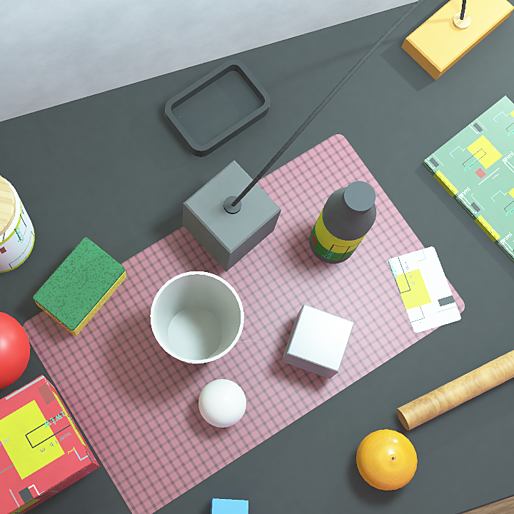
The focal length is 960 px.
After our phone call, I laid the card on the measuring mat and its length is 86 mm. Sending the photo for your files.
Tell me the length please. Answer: 86 mm
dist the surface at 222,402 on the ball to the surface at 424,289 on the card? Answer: 265 mm
